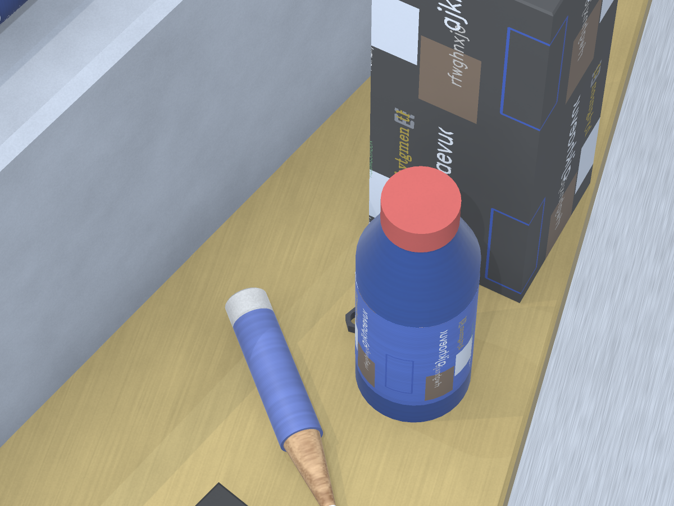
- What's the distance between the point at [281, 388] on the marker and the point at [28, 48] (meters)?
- 0.217 m
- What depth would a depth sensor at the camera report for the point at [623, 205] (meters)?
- 1.949 m
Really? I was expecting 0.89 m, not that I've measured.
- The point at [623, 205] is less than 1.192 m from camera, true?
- No
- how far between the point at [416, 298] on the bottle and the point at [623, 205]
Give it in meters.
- 1.034 m
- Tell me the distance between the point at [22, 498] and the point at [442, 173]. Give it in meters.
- 0.224 m
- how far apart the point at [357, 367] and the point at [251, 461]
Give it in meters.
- 0.058 m
